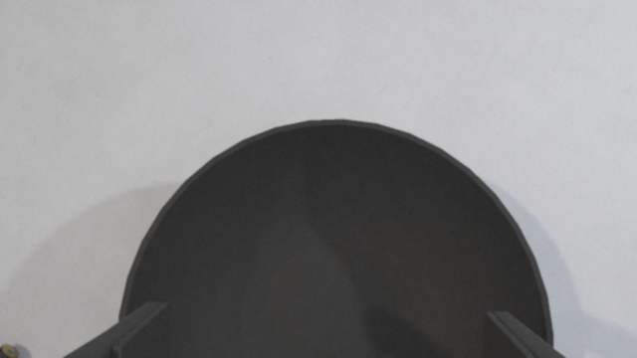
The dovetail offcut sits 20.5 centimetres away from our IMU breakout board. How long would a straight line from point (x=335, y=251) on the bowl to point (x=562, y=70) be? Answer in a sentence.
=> Taking depth into account, point (x=335, y=251) on the bowl and point (x=562, y=70) are 19.5 centimetres apart.
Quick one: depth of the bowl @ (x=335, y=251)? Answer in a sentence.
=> The distance between the lens and the bowl @ (x=335, y=251) is 24.2 centimetres.
